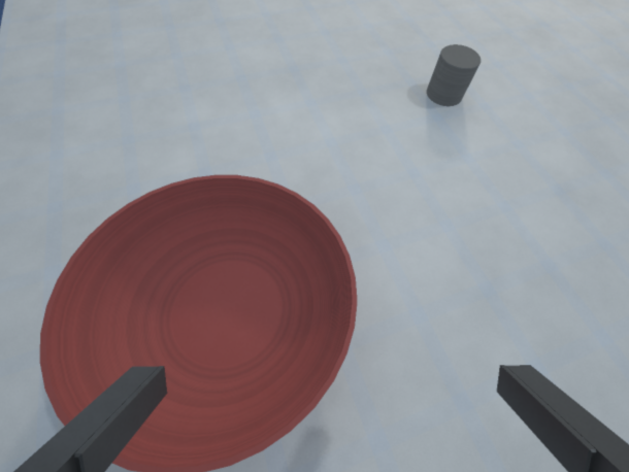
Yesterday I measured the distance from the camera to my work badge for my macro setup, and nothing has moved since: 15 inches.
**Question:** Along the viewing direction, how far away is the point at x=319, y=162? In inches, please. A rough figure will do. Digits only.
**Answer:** 11

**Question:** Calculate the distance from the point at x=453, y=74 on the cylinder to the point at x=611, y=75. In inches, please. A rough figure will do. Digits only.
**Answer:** 9

